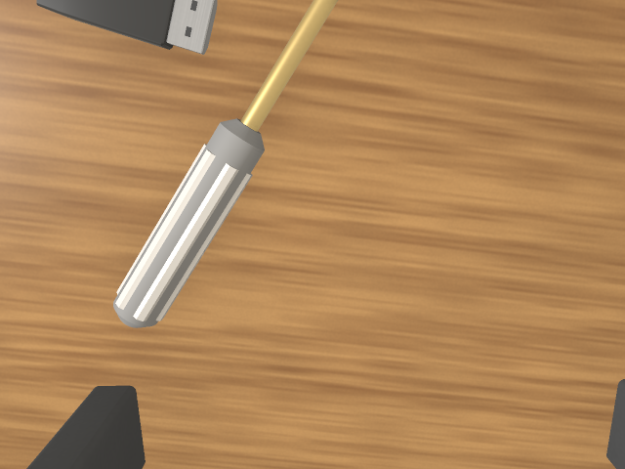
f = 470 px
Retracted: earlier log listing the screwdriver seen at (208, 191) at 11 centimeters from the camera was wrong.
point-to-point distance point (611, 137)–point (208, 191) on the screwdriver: 11 centimeters.
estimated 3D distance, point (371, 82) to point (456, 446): 11 centimeters.
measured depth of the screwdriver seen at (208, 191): 12 centimeters.
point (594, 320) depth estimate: 14 centimeters.
